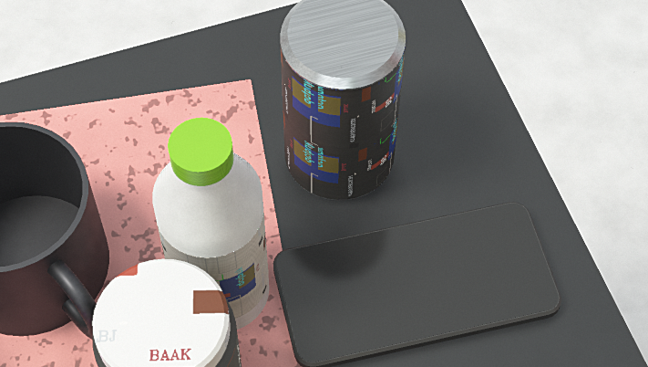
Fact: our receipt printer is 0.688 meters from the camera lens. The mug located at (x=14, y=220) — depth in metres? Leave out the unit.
0.739
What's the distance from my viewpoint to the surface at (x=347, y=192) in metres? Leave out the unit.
0.739
